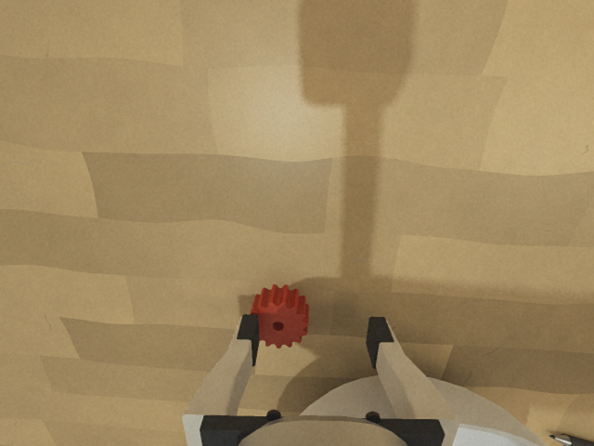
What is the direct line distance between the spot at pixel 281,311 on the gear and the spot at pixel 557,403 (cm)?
21.6 centimetres or so.
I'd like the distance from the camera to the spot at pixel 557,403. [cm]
The camera is 20.6 centimetres from the spot at pixel 557,403.
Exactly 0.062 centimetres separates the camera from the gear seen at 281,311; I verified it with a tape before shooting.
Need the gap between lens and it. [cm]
0.062 centimetres can't be right. It looks like about 16.2 centimetres.
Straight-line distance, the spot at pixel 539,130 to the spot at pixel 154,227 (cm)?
Roughly 19.9 centimetres.
